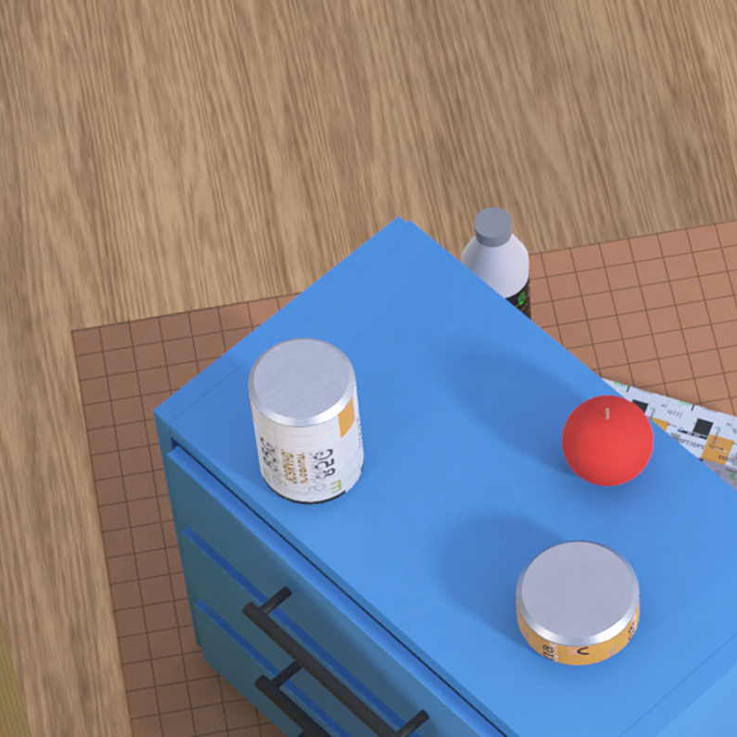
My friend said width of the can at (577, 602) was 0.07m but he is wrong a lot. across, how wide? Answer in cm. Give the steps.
Depth ≈ 273.3 cm
Edge pixels: (516, 602), (639, 602)
Apparent size = 639 - 516 = 123 px
Focal length ≈ 3980 px
Real size = depth · apparent size / focal length = 273.3 · 123 / 3980 = 8.4 cm
